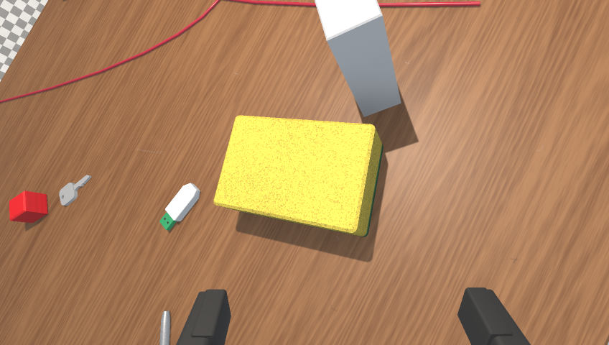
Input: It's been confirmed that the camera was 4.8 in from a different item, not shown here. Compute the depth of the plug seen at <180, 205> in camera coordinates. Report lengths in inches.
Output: 11.3 in
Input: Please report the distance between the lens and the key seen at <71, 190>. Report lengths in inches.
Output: 13.8 in
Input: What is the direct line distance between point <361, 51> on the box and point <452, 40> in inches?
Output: 4.2 in
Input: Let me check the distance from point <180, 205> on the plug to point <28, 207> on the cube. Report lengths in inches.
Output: 7.5 in
